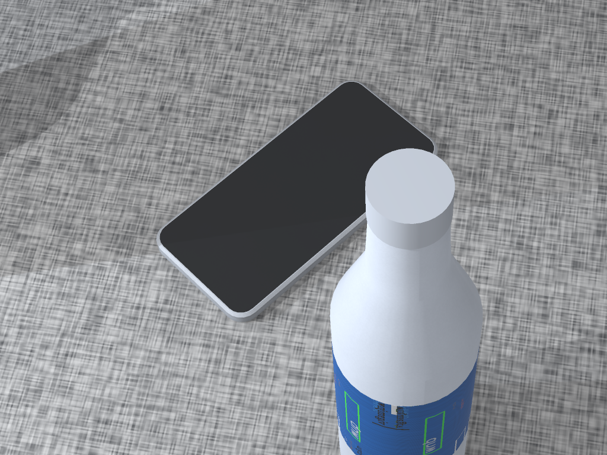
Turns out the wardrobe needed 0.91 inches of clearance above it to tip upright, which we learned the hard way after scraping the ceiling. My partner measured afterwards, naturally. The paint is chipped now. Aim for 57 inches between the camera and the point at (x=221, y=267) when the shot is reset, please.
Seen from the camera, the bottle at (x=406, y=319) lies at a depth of 19.8 inches.
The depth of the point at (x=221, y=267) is 27.7 inches.
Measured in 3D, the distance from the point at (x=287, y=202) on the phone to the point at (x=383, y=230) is 10.3 inches.
